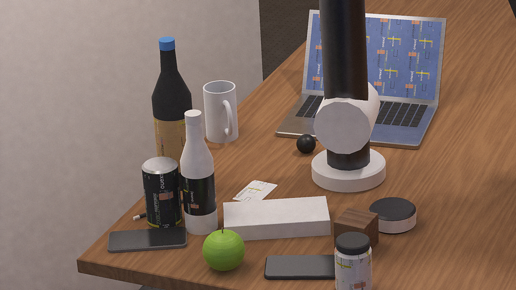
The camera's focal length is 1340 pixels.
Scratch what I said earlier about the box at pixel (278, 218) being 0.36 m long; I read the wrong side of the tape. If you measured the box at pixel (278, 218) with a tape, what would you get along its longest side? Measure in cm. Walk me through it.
Depth ≈ 241.1 cm
Edges: (224, 222), (329, 215)
Size in the image = √((329 − 224)² + (222 − 215)²) = 105 px
Real size = depth × size in the image ÷ focal length = 241.1 × 105 ÷ 1340 = 18.9 cm
